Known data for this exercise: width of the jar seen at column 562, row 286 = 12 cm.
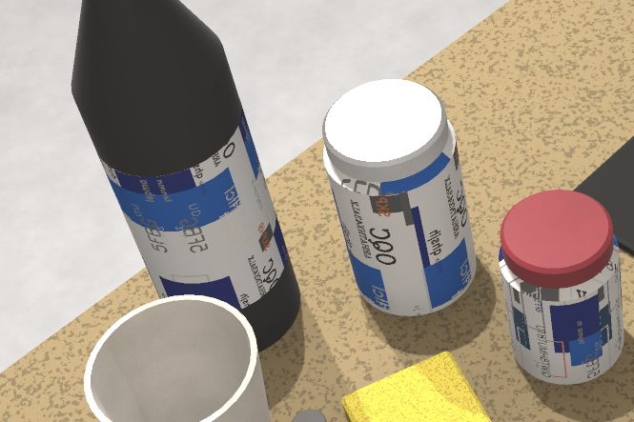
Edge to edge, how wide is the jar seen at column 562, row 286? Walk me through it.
True span ≈ 12.0 cm (from the question)
There's nothing to calculate: the width is 12.0 cm.
